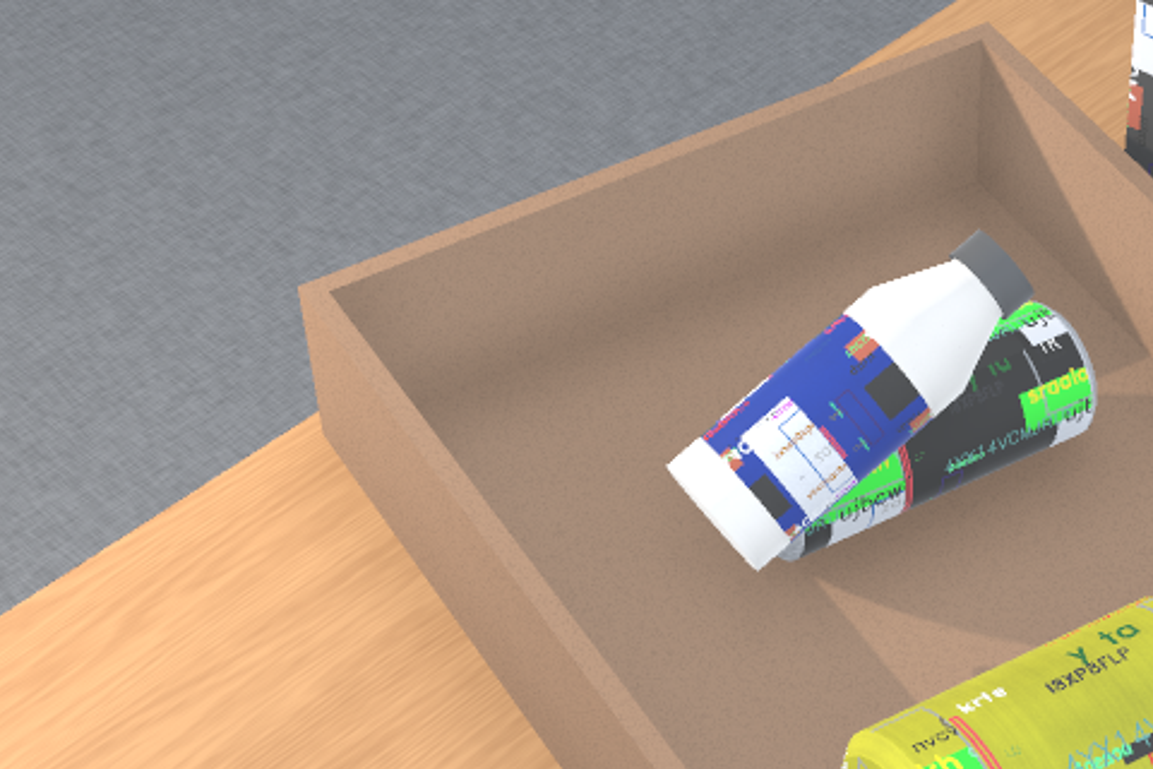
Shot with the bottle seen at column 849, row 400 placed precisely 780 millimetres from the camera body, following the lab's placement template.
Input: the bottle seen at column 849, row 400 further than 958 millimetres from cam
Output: Nope
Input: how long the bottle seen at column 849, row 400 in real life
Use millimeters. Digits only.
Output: 100
